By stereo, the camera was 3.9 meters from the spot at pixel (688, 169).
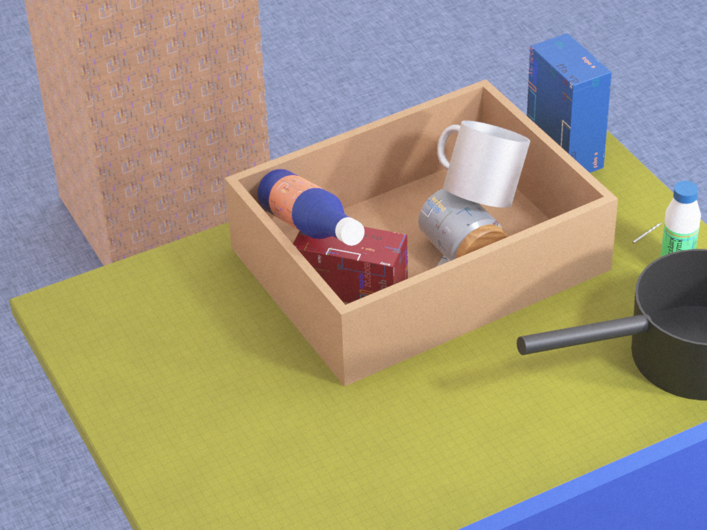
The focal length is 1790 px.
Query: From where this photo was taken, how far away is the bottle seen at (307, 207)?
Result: Relative to the camera, the bottle seen at (307, 207) sits at a depth of 2.16 meters.
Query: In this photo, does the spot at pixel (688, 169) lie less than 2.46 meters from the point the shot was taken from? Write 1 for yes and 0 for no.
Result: 0
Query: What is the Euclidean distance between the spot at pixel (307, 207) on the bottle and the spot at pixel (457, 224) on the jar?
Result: Measured in 3D, the distance from the spot at pixel (307, 207) on the bottle to the spot at pixel (457, 224) on the jar is 0.21 meters.
